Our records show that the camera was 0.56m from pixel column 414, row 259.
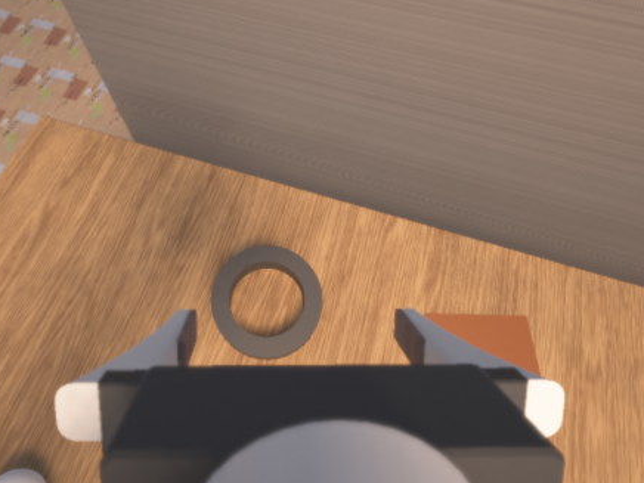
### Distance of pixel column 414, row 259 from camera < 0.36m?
no

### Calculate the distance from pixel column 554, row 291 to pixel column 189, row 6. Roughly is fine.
0.59m

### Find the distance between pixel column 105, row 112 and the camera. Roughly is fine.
1.71m

